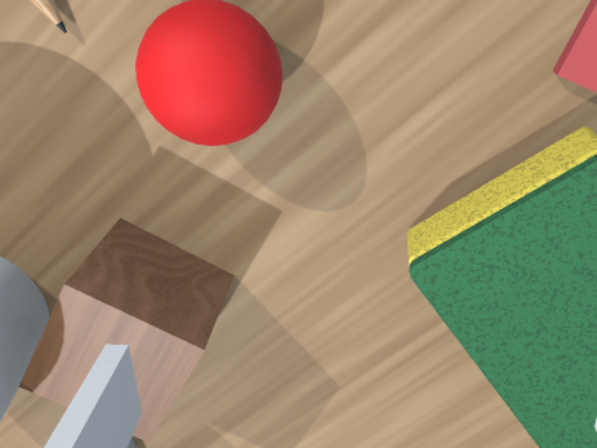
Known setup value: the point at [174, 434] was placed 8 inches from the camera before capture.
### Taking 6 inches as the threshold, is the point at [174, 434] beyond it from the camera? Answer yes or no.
yes

